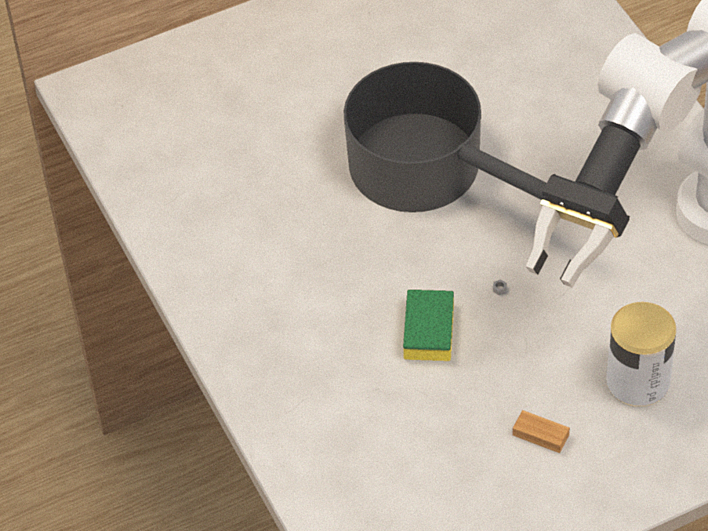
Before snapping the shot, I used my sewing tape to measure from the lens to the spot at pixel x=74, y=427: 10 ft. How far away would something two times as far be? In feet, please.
20
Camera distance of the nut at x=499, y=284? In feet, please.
7.6
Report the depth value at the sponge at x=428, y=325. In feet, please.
7.4
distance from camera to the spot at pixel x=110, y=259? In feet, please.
9.1
